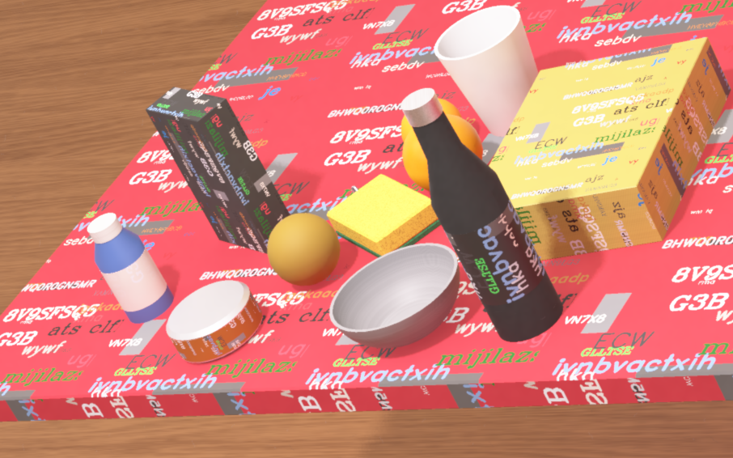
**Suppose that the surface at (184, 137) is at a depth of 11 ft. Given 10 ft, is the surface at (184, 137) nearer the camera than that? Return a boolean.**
False

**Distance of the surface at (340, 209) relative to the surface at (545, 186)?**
1 ft.

